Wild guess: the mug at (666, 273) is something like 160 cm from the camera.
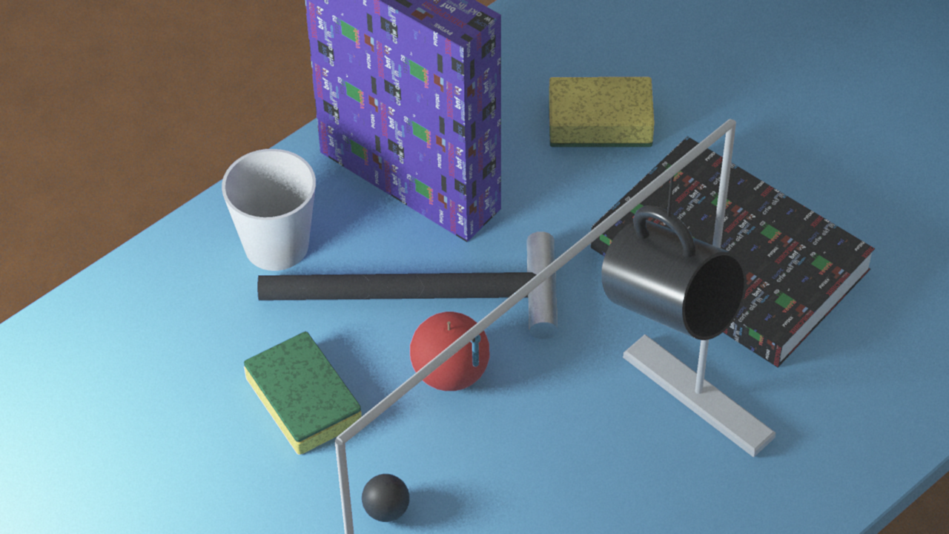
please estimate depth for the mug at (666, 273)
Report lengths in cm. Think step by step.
Physical size ~ 11.8 cm
Edge pixels: (613, 239), (735, 316)
Size in pixels = sqrt((735 - 613)**2 + (316 - 239)**2) = 144 px
Focal length ~ 2170 px
Distance = focal length * physical size / size in pixels = 2170 * 11.8 / 144 = 177.8 cm
